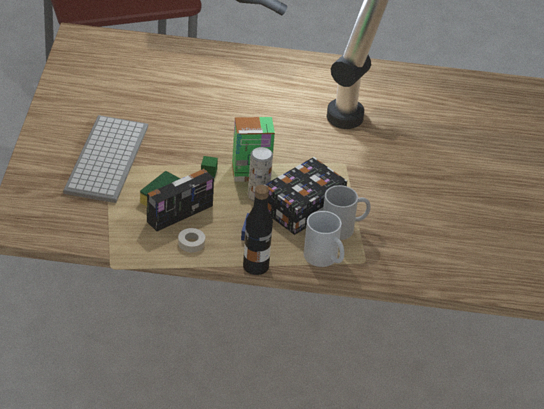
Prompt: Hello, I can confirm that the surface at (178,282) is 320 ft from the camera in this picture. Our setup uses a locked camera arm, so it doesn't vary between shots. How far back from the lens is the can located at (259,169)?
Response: Approximately 12.1 ft.

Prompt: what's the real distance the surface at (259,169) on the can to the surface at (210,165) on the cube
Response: Approximately 0.5 ft.

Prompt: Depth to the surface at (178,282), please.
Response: That 320 ft doesn't fit this picture. I'd estimate 14.9 ft.

